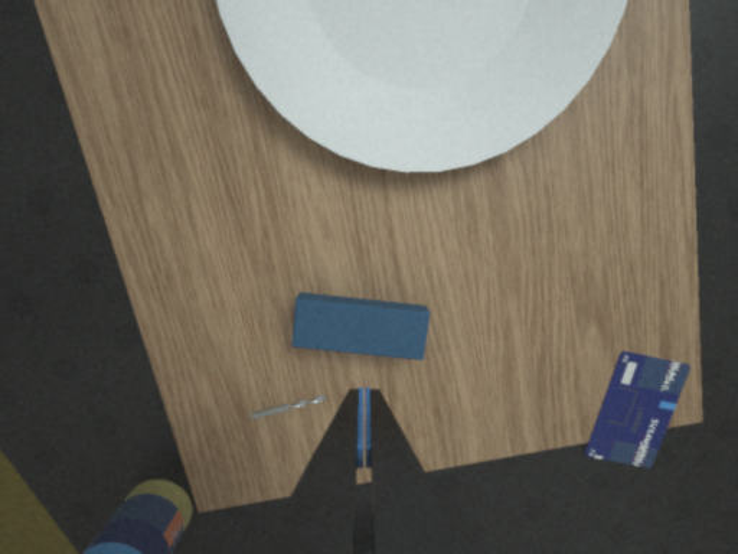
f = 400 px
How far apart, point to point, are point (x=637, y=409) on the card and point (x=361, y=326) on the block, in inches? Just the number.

8.6

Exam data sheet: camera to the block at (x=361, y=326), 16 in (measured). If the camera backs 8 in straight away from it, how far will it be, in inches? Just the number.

24

